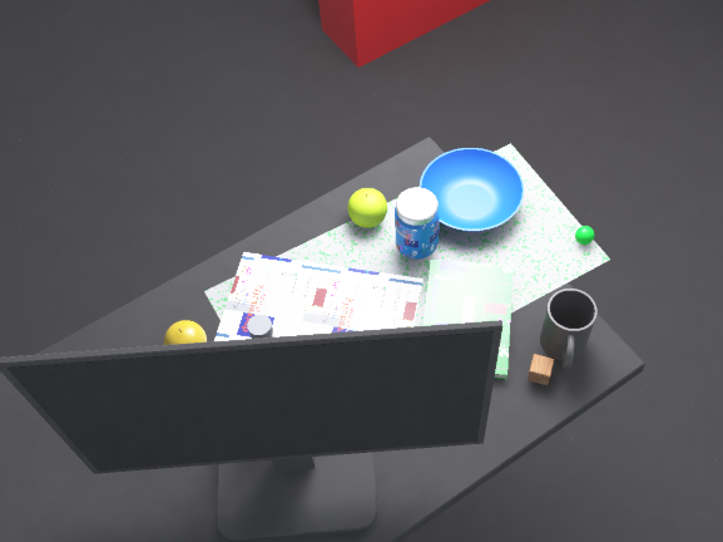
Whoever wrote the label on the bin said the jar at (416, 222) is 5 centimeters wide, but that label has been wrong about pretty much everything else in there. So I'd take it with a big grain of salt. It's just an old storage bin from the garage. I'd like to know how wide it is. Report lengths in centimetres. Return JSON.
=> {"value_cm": 6.5}
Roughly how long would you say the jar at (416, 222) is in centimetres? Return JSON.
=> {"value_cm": 11.5}
